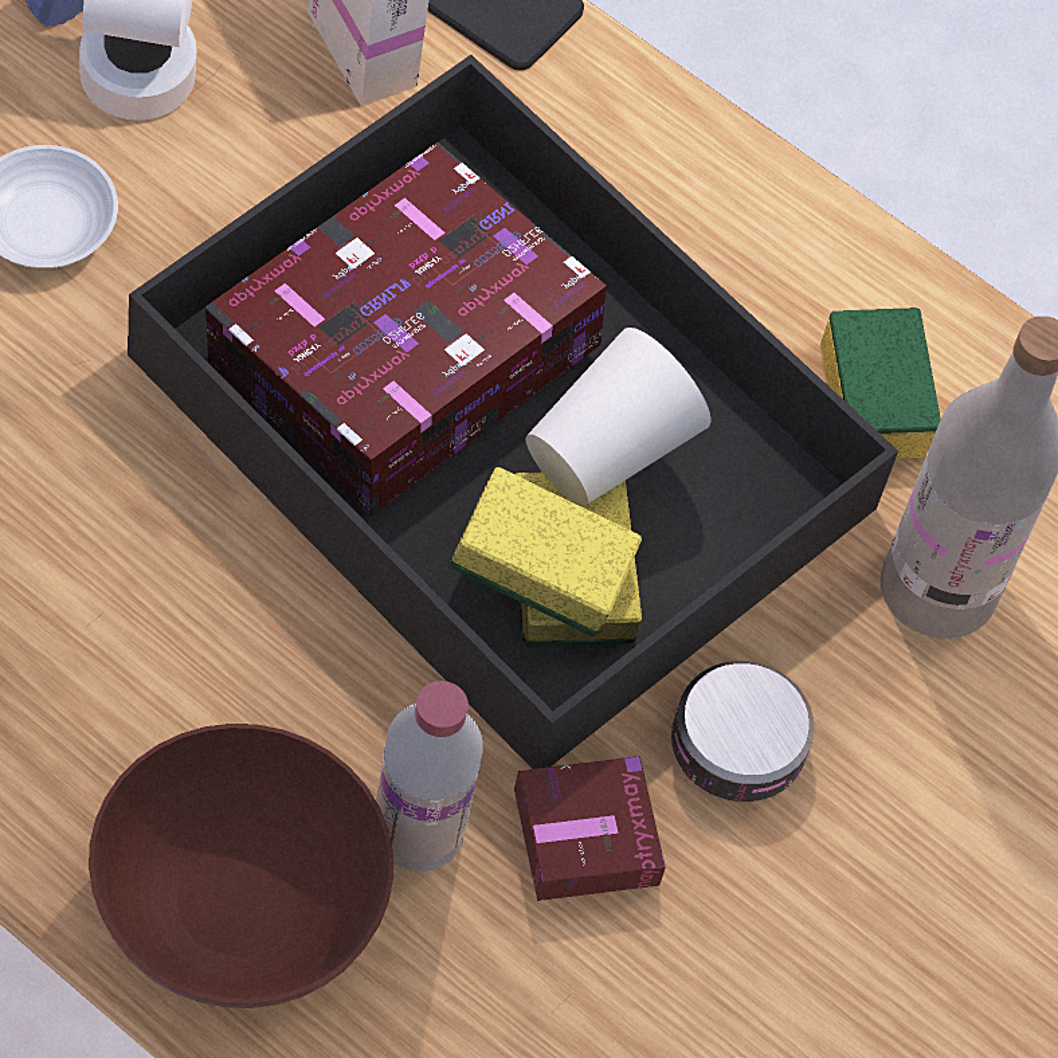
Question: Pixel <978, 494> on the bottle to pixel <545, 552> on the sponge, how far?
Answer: 0.27 metres

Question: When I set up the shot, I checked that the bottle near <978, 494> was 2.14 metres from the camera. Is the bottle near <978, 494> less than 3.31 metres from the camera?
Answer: yes

